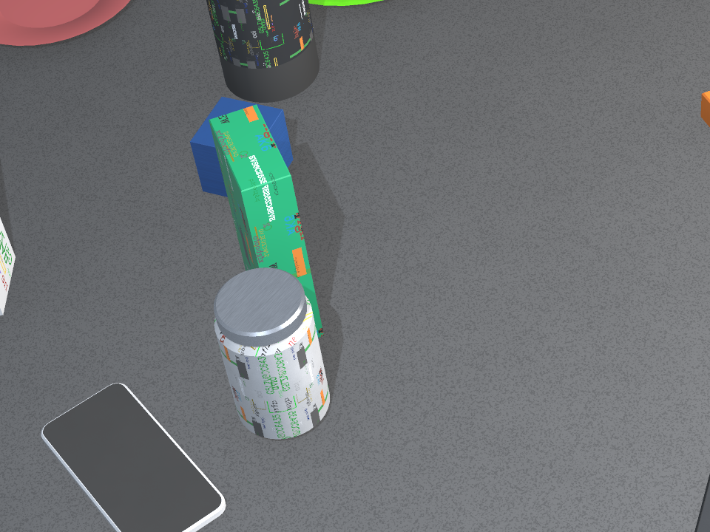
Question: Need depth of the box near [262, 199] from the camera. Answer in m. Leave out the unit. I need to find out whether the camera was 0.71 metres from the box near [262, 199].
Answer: 1.19

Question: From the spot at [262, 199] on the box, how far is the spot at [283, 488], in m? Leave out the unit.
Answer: 0.211

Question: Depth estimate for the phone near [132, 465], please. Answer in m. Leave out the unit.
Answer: 1.236

